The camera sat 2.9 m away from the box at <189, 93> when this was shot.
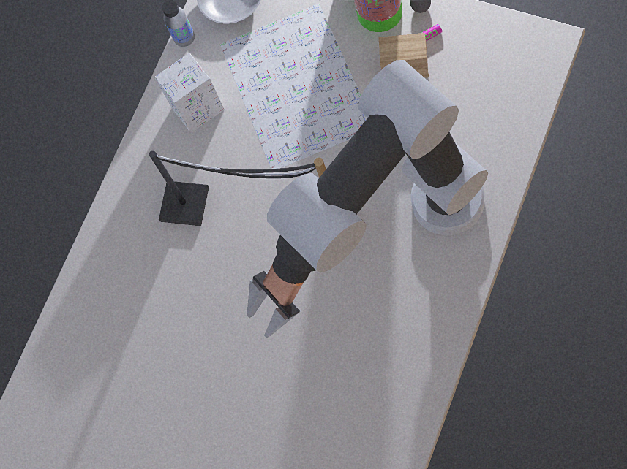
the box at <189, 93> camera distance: 2.9 m.
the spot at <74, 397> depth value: 2.9 m.
